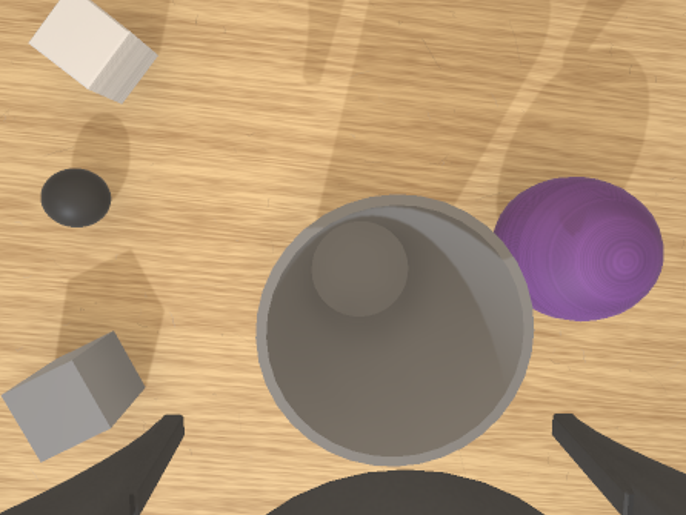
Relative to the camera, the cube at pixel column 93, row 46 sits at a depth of 15 centimeters.
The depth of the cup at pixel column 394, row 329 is 18 centimeters.
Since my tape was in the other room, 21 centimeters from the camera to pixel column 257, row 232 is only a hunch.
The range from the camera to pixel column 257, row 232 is 20 centimeters.
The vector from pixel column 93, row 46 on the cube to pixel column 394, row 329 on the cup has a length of 18 centimeters.
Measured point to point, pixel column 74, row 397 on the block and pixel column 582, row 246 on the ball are 22 centimeters apart.
